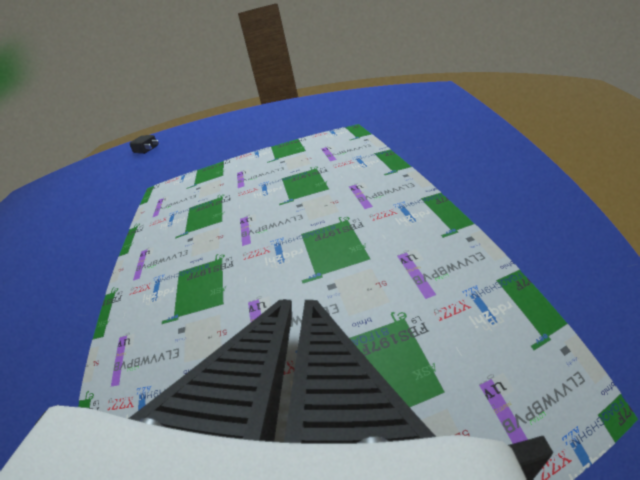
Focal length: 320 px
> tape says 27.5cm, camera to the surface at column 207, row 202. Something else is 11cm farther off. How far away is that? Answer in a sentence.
Going by the figure you gave, it's 38.5cm.
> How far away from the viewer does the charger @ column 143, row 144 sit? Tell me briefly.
45cm.
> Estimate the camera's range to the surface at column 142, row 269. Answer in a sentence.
The camera is 21.6cm from the surface at column 142, row 269.
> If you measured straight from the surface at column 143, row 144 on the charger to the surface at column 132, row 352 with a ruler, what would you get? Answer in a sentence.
It comes to 40.7cm.
